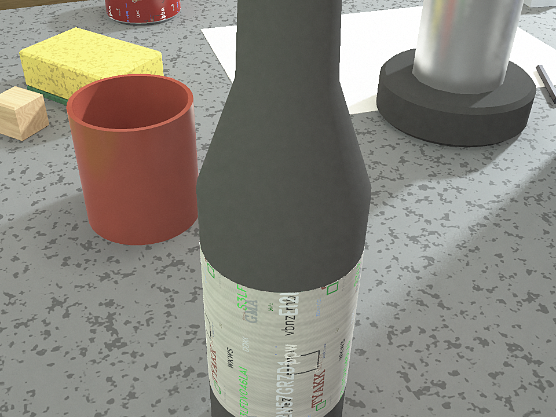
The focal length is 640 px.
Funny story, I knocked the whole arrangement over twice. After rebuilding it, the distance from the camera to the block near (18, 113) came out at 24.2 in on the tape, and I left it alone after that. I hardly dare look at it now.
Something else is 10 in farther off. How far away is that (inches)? 34.2 in
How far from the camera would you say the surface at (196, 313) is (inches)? 17.7 in
